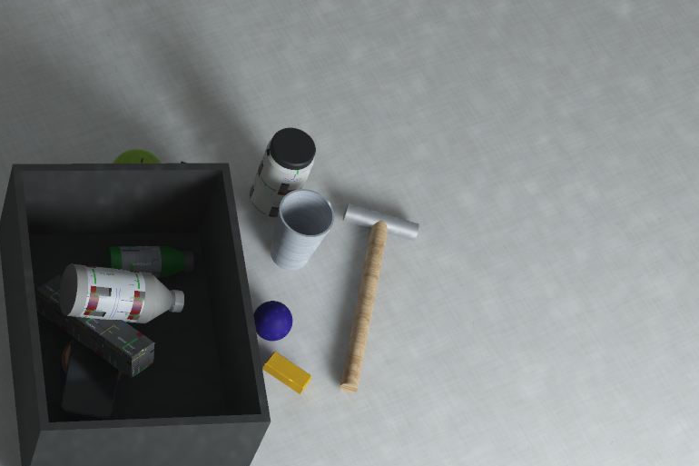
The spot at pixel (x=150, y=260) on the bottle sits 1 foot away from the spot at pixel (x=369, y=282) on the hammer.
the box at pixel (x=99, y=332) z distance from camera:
9 feet
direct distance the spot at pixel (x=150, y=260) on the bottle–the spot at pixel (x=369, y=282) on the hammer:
1 foot
